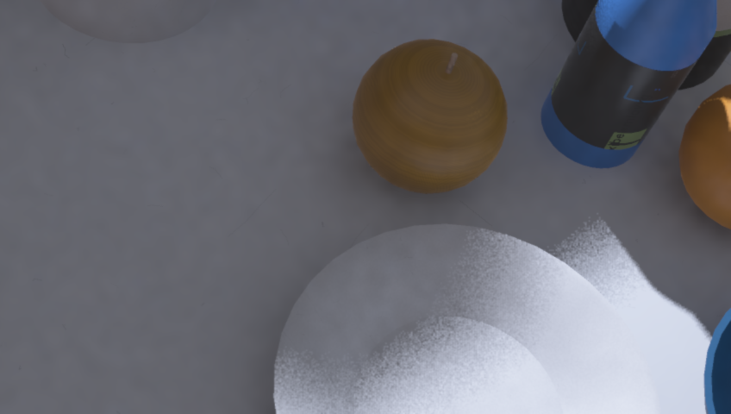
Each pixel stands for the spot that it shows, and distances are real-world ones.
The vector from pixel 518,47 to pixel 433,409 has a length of 20cm.
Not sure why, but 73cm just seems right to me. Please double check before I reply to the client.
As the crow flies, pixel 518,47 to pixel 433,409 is 20cm.
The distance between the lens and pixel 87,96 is 51cm.
